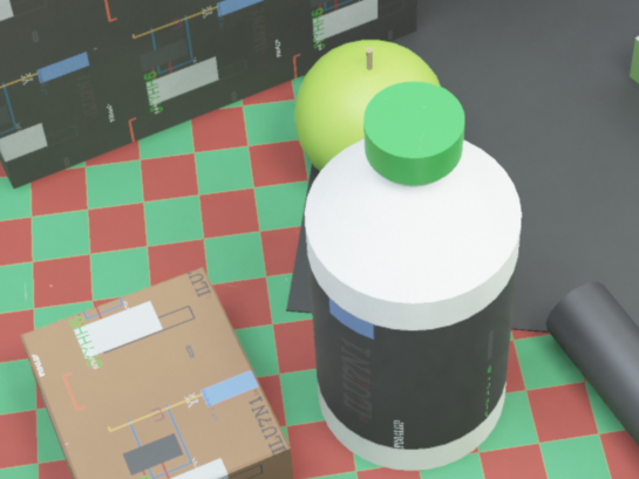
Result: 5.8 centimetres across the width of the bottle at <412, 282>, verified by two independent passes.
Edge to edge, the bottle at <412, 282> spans 5.8 centimetres.
